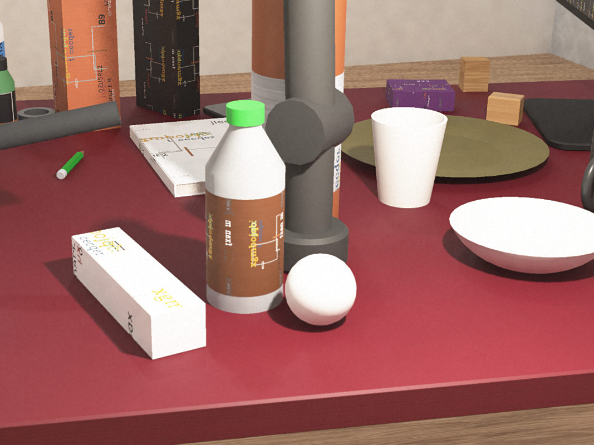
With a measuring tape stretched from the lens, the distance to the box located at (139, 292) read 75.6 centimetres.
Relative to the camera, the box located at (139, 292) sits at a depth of 75.6 centimetres.
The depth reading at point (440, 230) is 98 centimetres.
